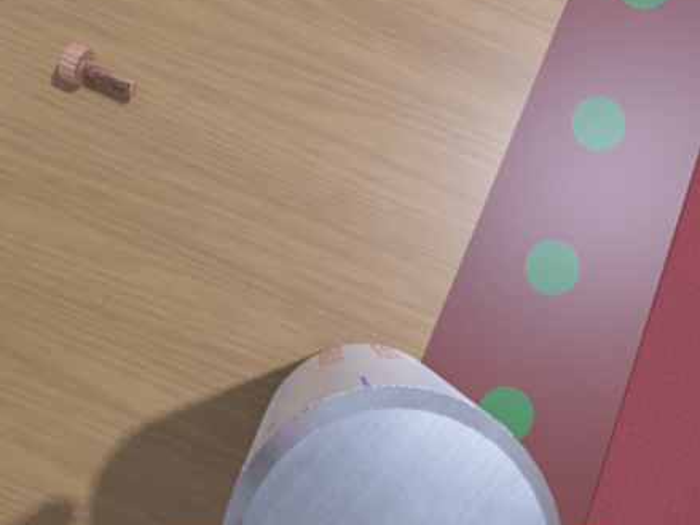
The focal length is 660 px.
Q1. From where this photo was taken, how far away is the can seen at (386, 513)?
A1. 13.7 centimetres

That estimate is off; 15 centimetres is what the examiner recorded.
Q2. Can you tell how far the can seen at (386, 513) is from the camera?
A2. 15 centimetres

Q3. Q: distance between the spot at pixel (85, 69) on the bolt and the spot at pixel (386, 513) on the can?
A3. 20.6 centimetres

